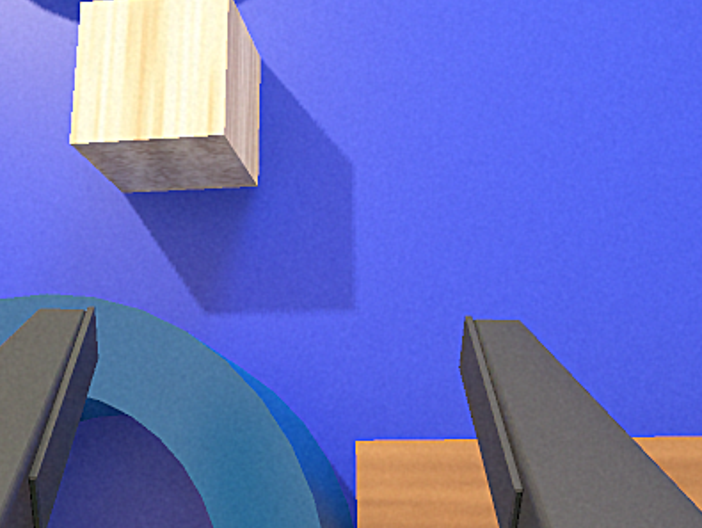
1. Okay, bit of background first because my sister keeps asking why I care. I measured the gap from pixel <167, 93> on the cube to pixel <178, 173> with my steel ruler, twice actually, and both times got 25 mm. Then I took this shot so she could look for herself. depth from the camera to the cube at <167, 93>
The camera is 214 mm from the cube at <167, 93>.
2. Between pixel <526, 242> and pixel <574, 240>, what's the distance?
It comes to 11 mm.
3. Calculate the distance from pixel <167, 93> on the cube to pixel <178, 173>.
It comes to 25 mm.
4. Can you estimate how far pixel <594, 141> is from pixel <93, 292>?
Straight line: 124 mm.
